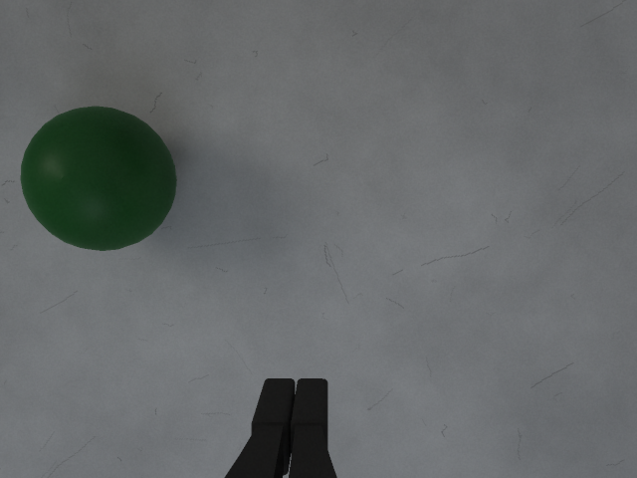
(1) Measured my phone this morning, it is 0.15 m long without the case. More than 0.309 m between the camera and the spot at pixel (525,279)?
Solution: nope
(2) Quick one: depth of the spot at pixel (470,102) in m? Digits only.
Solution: 0.223
